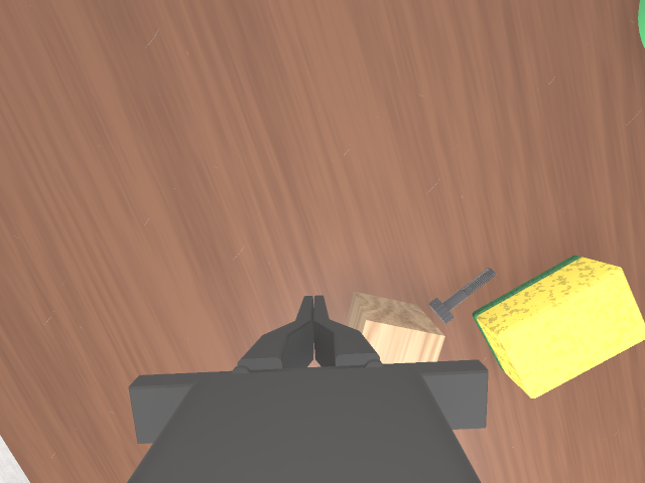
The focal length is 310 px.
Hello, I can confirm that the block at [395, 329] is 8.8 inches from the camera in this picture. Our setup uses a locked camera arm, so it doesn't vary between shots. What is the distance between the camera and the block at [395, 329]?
8.8 inches
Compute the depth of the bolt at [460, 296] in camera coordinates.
approx. 10.6 inches
